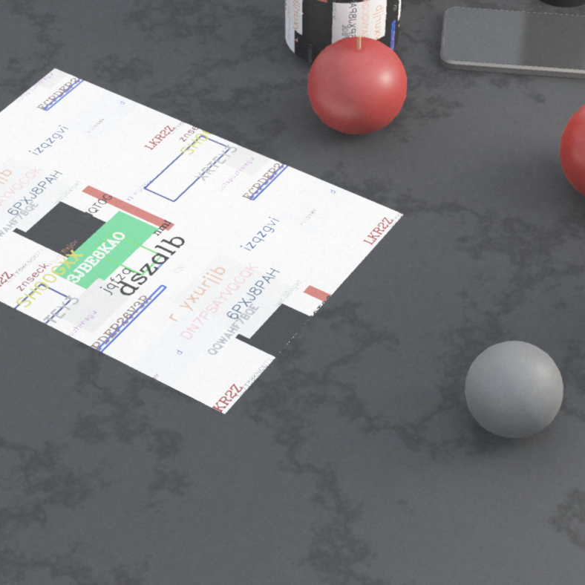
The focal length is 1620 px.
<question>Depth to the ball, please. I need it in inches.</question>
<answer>35.6 inches.</answer>
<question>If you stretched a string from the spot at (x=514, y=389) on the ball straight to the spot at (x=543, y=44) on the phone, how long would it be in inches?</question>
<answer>15.2 inches.</answer>
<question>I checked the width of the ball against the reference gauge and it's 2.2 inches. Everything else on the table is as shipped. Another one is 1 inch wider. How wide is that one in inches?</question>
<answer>3.2 inches.</answer>
